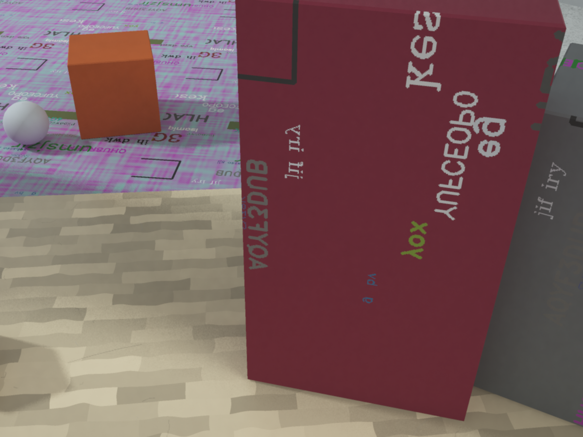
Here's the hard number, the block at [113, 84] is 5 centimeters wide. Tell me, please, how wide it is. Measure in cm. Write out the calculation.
Real size = 5.0 cm (from the question)
No estimate is needed, so the answer is 5.0 cm.
